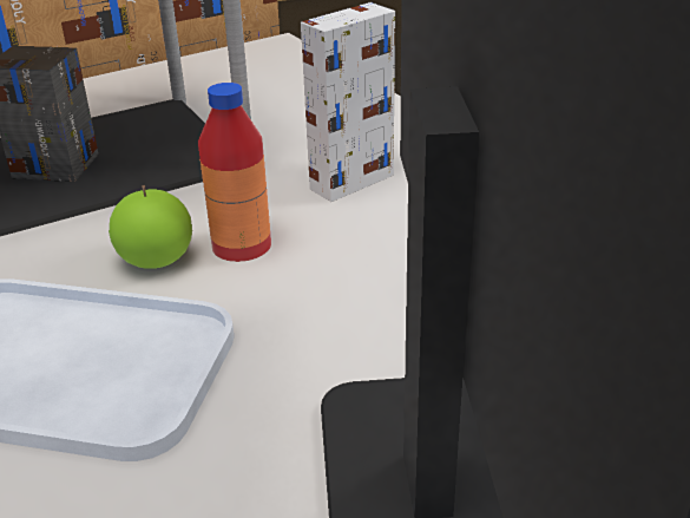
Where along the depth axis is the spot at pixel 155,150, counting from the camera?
1006 mm

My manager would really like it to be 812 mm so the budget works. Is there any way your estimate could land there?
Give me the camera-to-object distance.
1006 mm

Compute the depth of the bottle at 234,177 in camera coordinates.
770 mm

